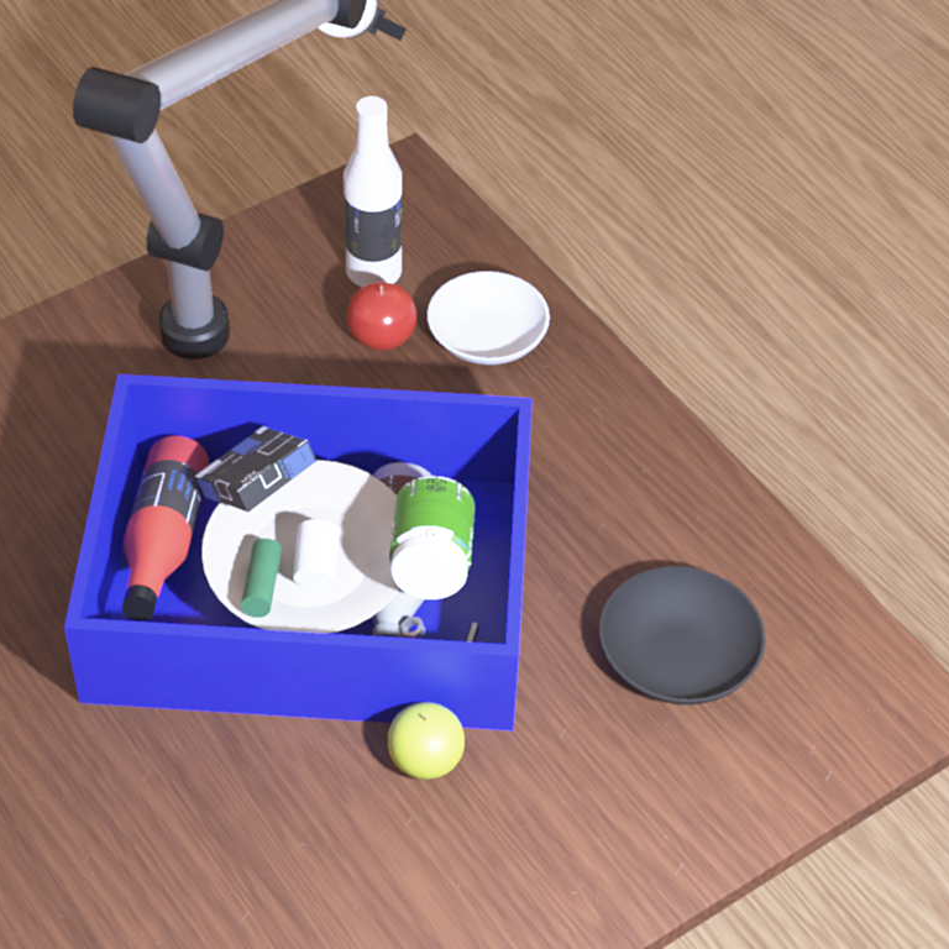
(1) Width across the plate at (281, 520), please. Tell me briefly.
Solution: The plate at (281, 520): about 0.6 ft.
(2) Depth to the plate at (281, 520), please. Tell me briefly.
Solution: It's 6.9 ft away.
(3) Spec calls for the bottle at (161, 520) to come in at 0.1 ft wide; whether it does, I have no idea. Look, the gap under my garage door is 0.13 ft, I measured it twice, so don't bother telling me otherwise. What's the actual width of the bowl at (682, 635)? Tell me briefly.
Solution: 0.5 ft wide.
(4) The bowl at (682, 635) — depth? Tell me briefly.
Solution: I'd estimate 6.8 ft.
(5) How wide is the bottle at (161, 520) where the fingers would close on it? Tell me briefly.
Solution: It's about 0.2 ft across.
